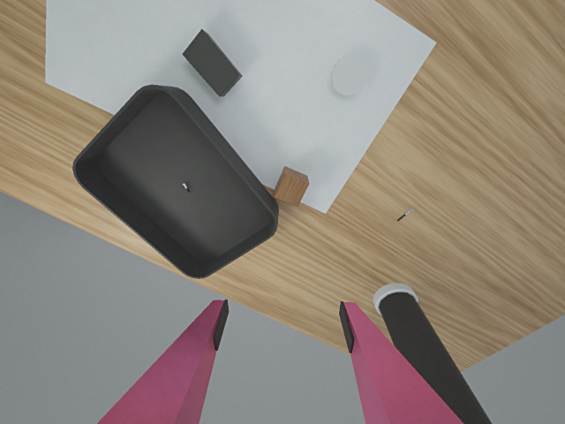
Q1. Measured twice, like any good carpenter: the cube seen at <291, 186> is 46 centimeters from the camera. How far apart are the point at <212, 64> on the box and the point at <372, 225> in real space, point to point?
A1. ~47.1 centimeters

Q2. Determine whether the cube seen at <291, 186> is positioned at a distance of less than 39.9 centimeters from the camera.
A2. no

